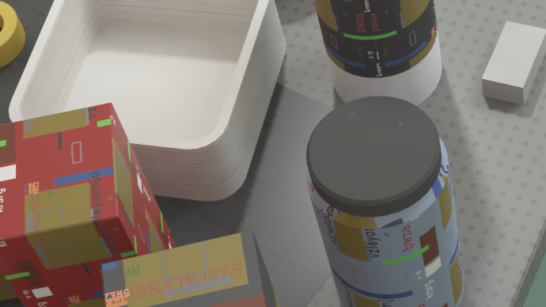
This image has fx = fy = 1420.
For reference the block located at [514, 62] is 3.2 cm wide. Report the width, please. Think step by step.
Real size ≈ 3.2 cm (as stated)
No estimate is needed, so the answer is 3.2 cm.
